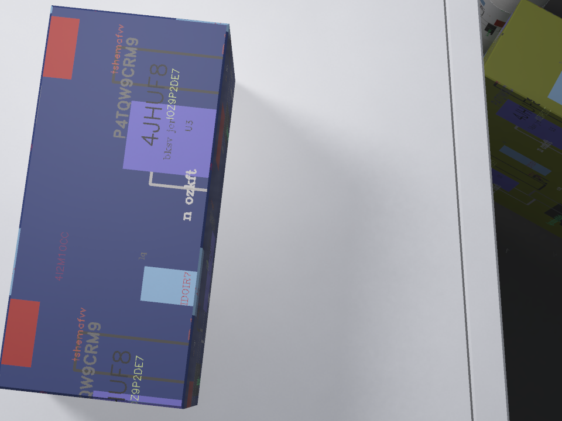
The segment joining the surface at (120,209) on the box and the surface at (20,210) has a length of 9.1 centimeters.
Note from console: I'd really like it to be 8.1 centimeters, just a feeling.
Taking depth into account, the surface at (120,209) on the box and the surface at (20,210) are 9.1 centimeters apart.
